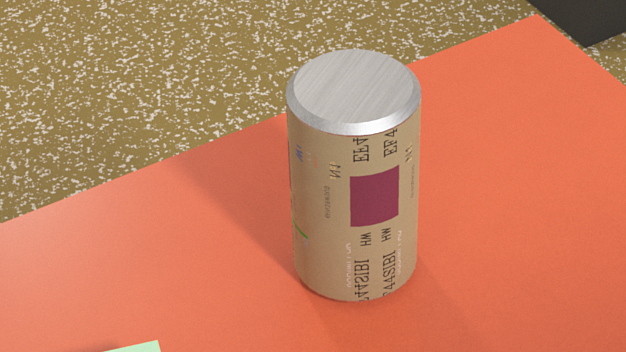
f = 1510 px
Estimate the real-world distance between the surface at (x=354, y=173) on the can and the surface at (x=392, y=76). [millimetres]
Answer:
Roughly 52 mm
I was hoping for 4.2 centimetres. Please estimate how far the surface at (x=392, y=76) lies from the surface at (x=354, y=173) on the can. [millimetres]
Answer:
Roughly 52 mm
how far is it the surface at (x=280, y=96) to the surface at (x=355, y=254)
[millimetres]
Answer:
Roughly 1433 mm
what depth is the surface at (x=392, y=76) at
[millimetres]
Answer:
Roughly 738 mm
